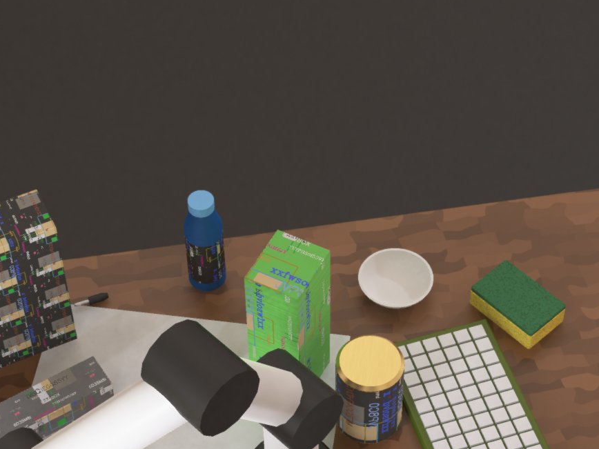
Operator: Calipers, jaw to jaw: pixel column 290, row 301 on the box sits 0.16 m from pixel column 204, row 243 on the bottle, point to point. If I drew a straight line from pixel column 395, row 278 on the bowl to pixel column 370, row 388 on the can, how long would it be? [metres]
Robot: 0.19 m.
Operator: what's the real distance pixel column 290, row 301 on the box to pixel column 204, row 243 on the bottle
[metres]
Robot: 0.16 m.
